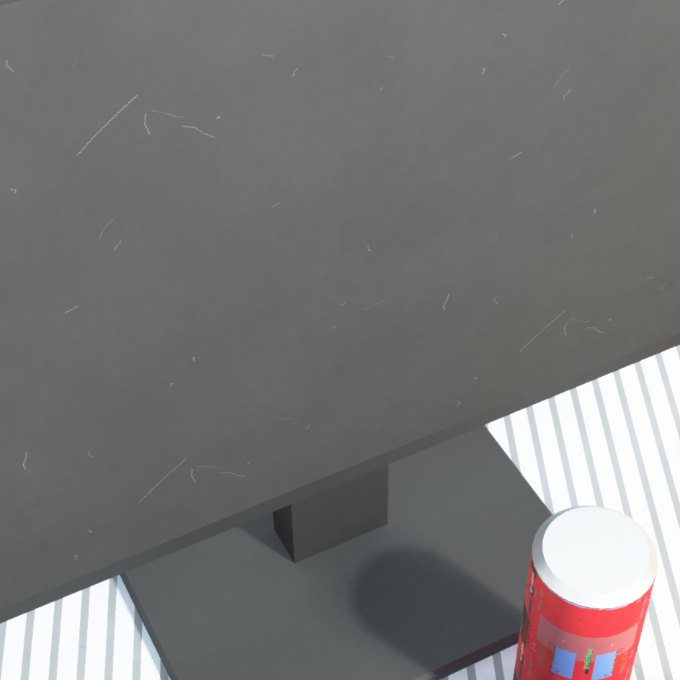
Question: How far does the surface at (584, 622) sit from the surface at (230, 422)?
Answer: approximately 6.9 inches

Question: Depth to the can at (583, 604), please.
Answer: approximately 23.9 inches

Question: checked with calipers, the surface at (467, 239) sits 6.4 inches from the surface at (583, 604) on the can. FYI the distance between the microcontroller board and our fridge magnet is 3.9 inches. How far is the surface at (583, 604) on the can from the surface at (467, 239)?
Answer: 6.4 inches

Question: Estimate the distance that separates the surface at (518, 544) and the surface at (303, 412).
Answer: approximately 6.6 inches

